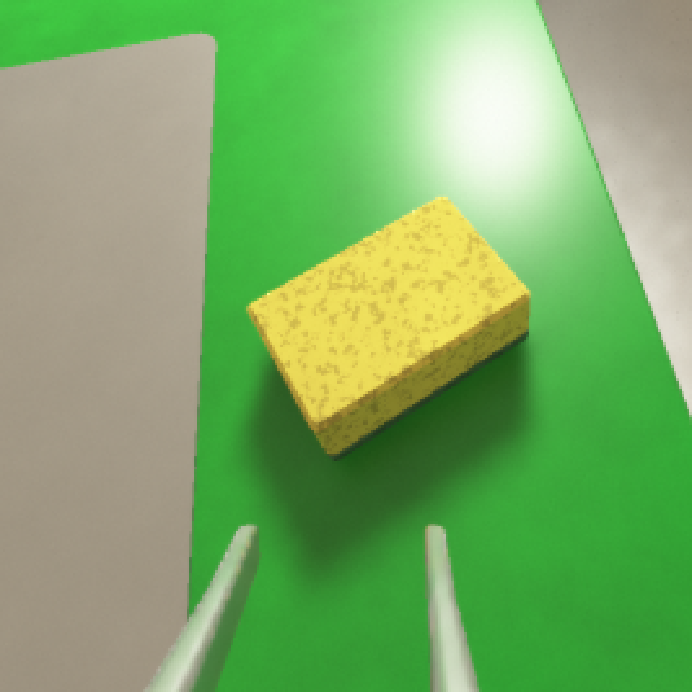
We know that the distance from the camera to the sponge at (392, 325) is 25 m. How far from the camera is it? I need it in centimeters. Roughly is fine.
That 25 m doesn't fit this picture. I'd estimate 25 cm.
